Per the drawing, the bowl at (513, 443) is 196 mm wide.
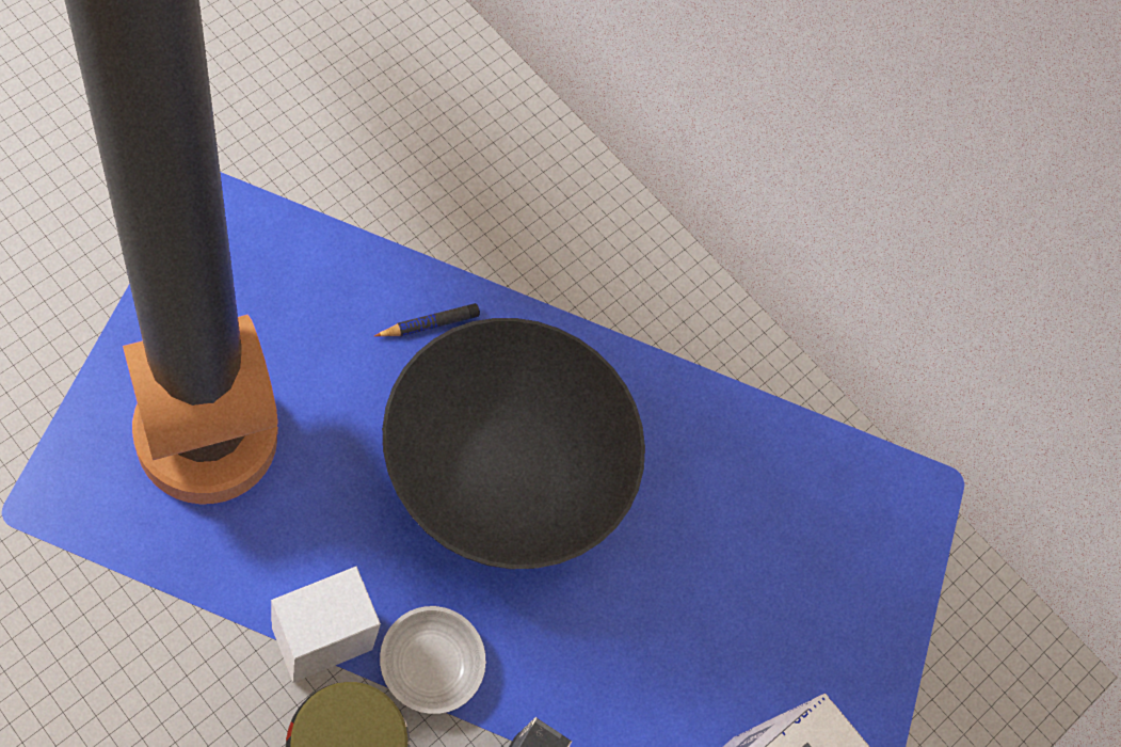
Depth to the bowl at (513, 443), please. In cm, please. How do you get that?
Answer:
Real span: about 19.6 cm (from the question)
Opposite edges: (383, 443), (644, 443)
Apparent span = 644 - 383 = 261 px
Focal length: about 1360 px
Distance from the camera = focal length * real span / apparent span = 1360 * 19.6 / 261 = 102.1 cm
